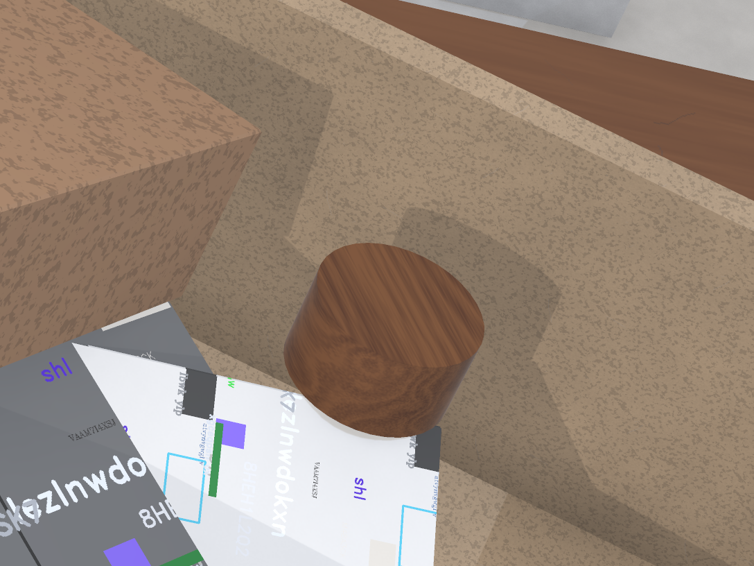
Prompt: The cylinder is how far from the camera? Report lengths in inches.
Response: 33in

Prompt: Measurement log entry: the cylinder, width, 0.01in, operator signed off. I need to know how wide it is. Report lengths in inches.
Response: Roughly 2.1in. The 0.01in figure must have the wrong number or unit.

